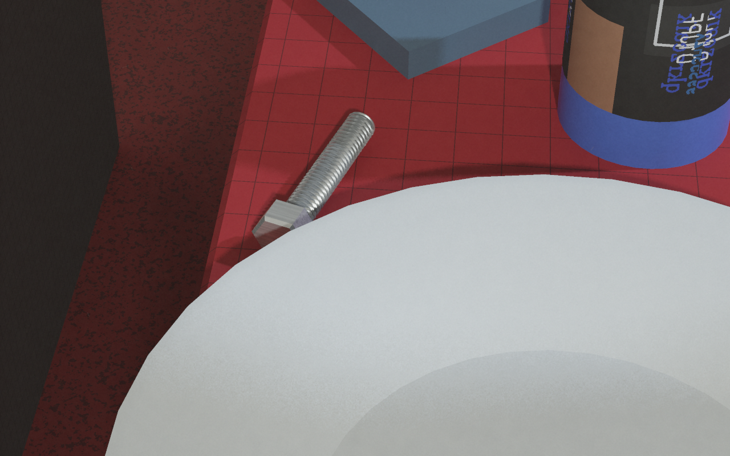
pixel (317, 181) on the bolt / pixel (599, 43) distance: 7.5 centimetres
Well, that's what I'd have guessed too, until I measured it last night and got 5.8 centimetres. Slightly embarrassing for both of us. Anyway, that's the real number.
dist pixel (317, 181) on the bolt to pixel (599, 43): 5.8 centimetres
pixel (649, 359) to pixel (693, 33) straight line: 6.2 centimetres
